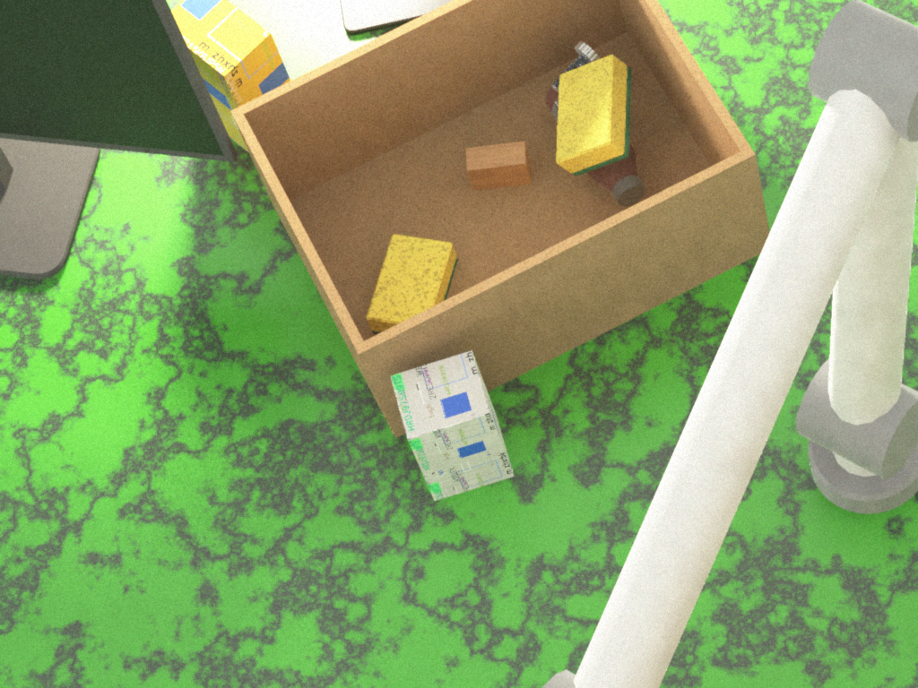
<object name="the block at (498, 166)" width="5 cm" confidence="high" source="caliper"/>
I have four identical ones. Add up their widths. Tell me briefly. That would be 20 cm.
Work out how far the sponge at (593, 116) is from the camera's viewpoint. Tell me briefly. Relative to the camera, the sponge at (593, 116) sits at a depth of 354 cm.
